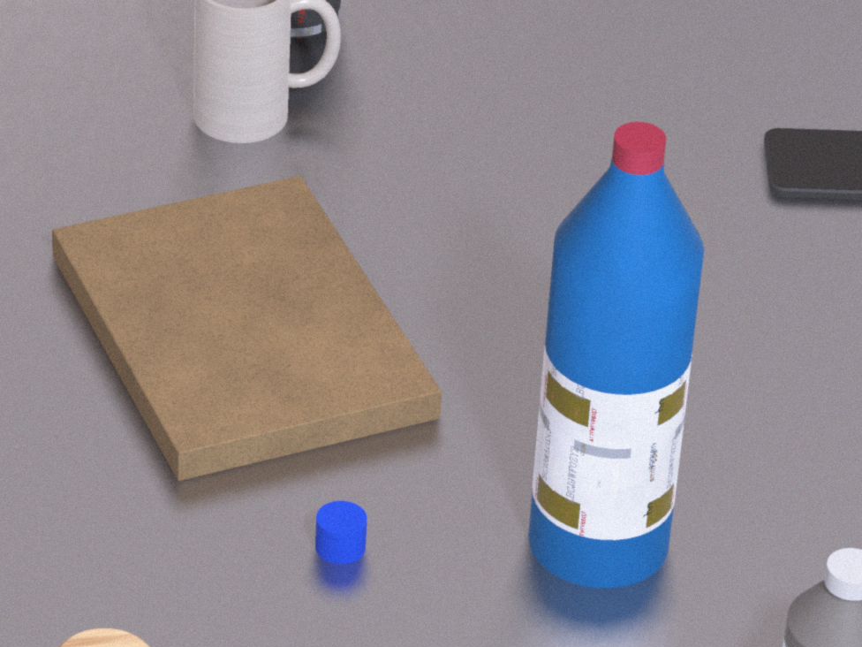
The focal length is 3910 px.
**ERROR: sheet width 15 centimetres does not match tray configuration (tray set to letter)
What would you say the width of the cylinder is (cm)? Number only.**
3

